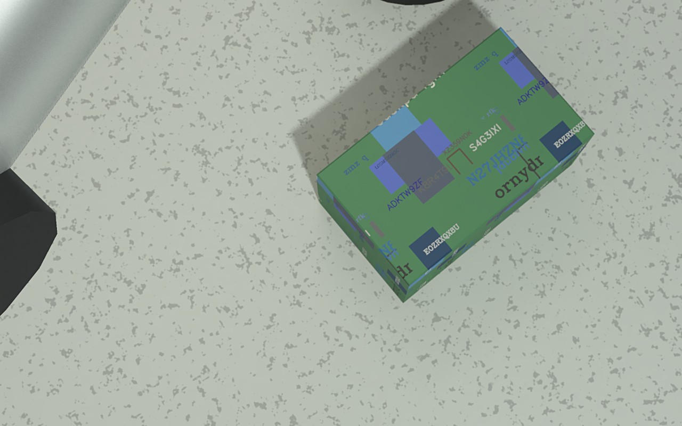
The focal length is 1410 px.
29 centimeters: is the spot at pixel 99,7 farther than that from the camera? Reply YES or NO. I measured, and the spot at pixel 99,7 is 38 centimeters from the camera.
YES
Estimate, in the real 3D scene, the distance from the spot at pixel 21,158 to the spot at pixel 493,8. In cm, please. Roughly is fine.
27
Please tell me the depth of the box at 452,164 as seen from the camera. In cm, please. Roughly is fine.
68
